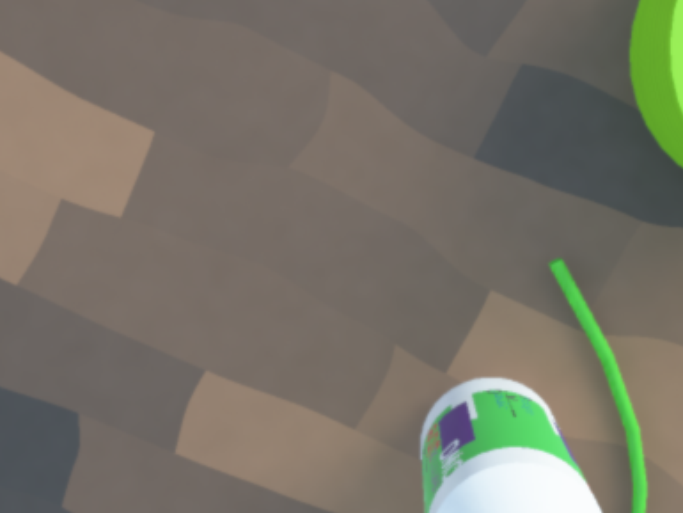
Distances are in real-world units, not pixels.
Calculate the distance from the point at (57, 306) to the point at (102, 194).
4.9 cm

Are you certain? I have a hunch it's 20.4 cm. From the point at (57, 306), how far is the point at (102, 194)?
4.9 cm

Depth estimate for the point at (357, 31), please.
31.4 cm

